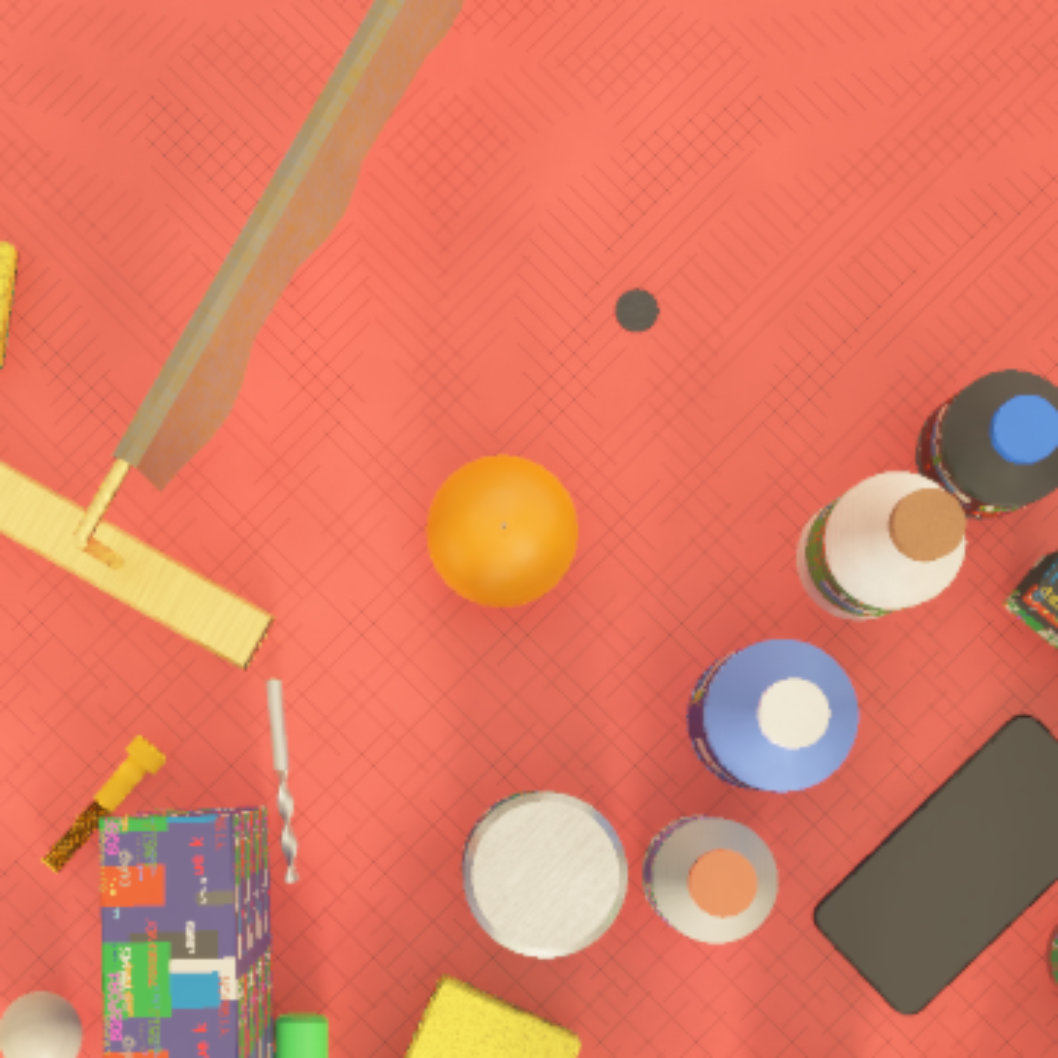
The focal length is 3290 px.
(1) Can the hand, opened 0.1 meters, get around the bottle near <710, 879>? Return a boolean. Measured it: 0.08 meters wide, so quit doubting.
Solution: True
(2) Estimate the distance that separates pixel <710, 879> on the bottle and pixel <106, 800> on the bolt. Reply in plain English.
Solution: A string stretched from pixel <710, 879> on the bottle to pixel <106, 800> on the bolt would measure 0.4 meters.
